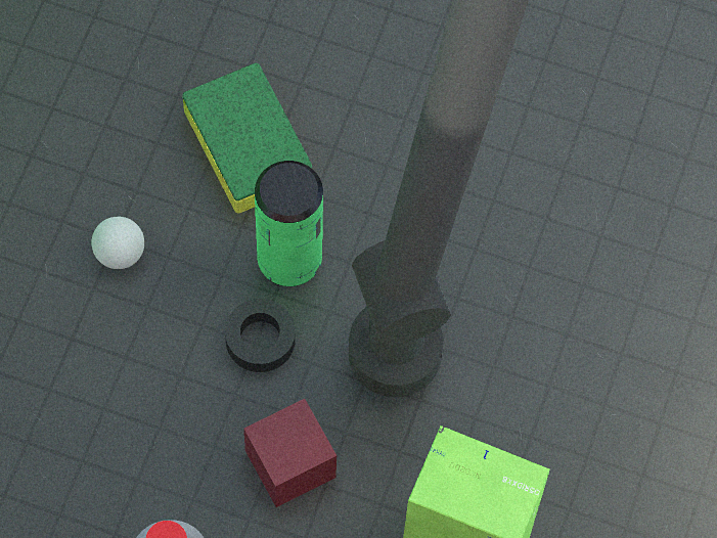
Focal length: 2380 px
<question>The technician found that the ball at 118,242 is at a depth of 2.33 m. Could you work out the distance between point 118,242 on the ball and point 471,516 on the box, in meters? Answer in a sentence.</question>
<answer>It comes to 0.49 m.</answer>
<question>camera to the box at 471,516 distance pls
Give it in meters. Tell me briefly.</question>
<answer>Depth: 2.07 m.</answer>
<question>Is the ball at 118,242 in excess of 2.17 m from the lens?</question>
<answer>Yes.</answer>
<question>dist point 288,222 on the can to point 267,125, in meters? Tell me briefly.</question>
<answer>Straight line: 0.2 m.</answer>
